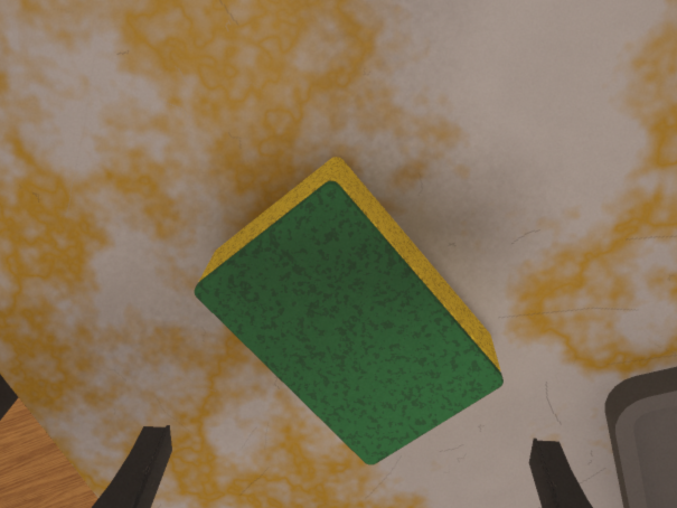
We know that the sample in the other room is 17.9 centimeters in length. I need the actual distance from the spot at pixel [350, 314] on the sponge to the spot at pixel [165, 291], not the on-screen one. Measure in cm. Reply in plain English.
Straight-line distance, the spot at pixel [350, 314] on the sponge to the spot at pixel [165, 291]: 9 centimeters.

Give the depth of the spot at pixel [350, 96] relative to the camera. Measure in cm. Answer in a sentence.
Measured from the camera, the spot at pixel [350, 96] is 25.9 centimeters away.

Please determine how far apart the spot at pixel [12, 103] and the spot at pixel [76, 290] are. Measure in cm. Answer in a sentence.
A string stretched from the spot at pixel [12, 103] to the spot at pixel [76, 290] would measure 8.1 centimeters.

